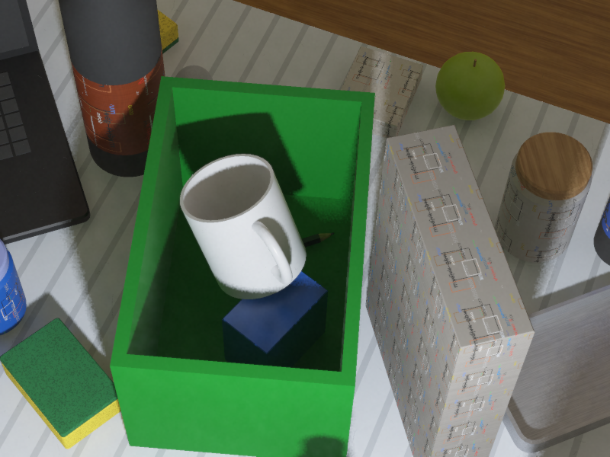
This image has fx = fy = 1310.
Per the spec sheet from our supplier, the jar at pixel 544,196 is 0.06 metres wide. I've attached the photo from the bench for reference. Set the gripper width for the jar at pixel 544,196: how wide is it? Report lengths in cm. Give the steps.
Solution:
Actual span ~ 6.0 cm (given)
No estimate is needed, so the answer is 6.0 cm.
